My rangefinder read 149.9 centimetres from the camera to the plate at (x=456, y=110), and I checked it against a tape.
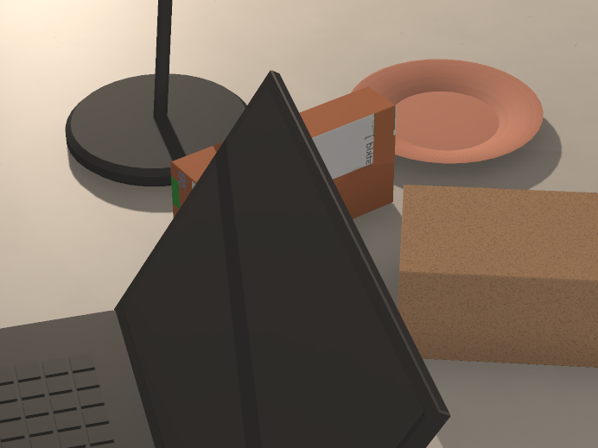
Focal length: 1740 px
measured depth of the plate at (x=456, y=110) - 149.9 centimetres.
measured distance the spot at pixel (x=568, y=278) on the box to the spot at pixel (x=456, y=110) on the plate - 34.3 centimetres.
